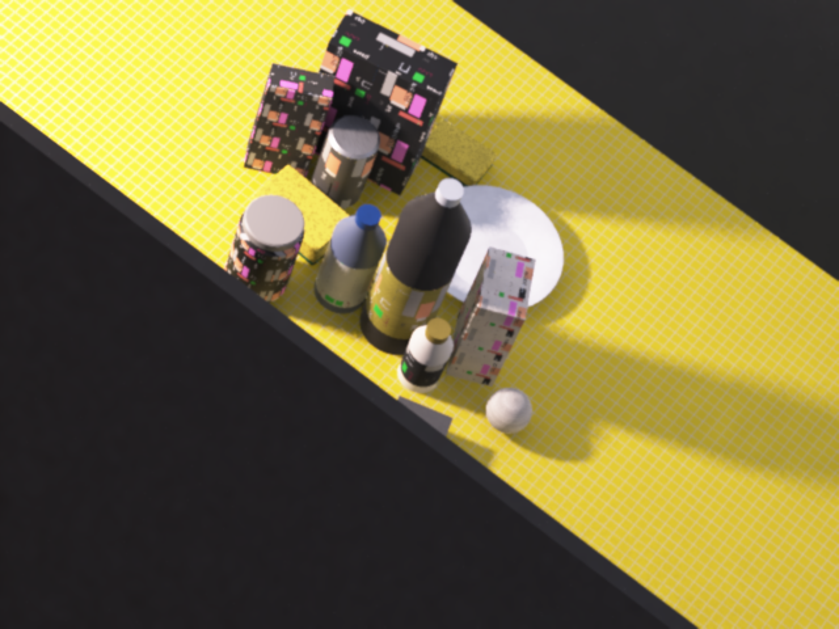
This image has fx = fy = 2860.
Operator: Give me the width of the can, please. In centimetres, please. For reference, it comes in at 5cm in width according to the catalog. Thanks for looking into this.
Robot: 5
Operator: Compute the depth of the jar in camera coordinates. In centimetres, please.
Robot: 261
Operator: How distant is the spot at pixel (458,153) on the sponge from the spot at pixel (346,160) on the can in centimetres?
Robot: 16
